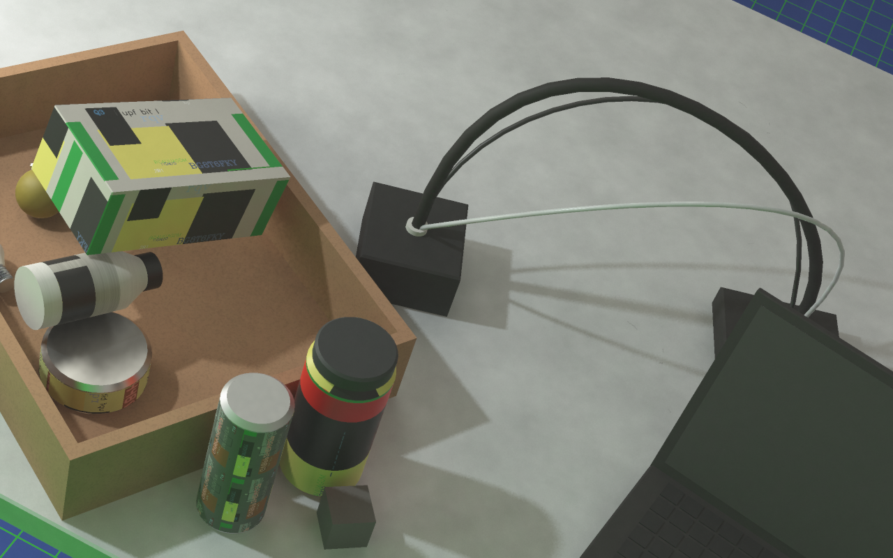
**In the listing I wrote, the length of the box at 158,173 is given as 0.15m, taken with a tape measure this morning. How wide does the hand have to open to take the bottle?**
0.04m.

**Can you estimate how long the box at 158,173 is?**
0.15m.

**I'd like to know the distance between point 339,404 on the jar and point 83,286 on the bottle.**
0.17m.

